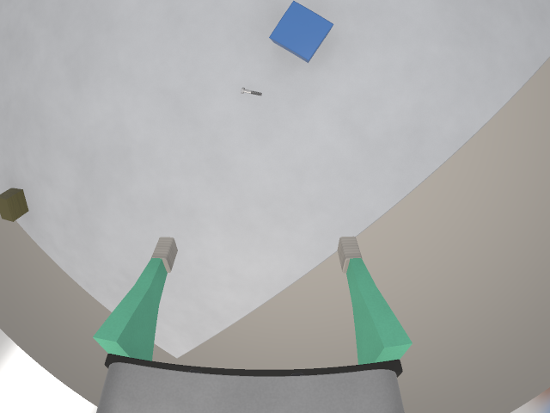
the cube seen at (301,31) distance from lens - 17.2 cm
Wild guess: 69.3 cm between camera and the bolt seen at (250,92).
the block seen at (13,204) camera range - 27.9 cm
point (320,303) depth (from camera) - 135.8 cm
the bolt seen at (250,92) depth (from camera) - 22.2 cm
